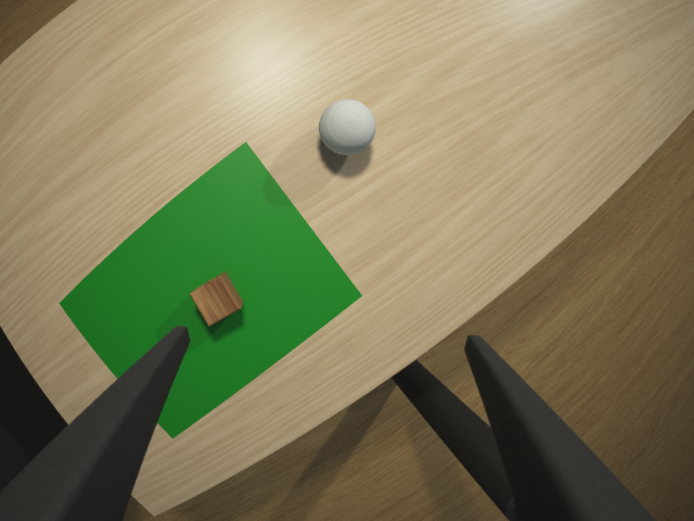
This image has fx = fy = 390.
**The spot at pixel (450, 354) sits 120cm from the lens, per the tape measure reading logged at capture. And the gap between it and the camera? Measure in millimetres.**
1200 mm

